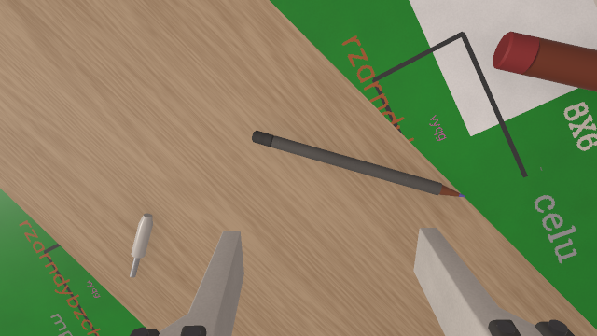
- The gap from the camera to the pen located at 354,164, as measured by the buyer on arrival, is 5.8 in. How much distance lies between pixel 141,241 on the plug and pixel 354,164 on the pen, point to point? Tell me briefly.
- 4.3 in
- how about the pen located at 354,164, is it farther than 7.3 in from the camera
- no
